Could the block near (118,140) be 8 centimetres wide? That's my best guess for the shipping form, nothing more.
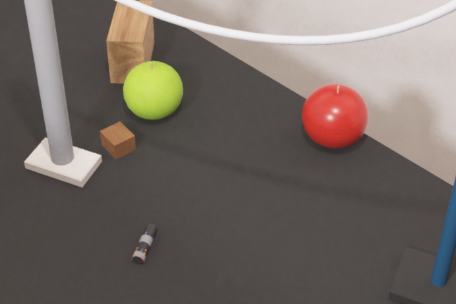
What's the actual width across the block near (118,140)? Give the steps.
Distance ≈ 110.2 cm
Edges: (104, 147), (131, 133)
Apparent size = √((131 − 104)² + (147 − 133)²) = 30 px
Focal length ≈ 850 px
True size = distance × apparent size / focal length = 110.2 × 30 / 850 = 3.9 cm
